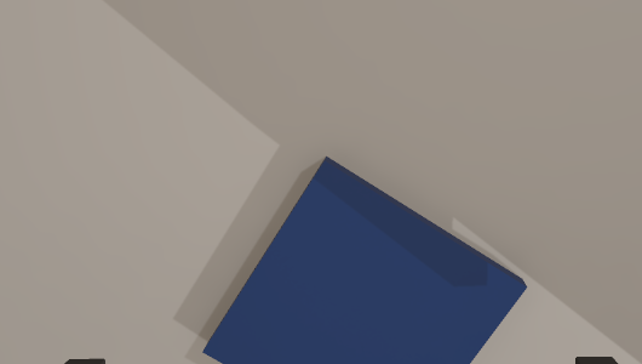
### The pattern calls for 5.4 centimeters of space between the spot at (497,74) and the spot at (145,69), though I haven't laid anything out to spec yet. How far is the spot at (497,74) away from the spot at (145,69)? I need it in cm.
6.9 centimeters

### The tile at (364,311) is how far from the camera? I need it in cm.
13.2 centimeters

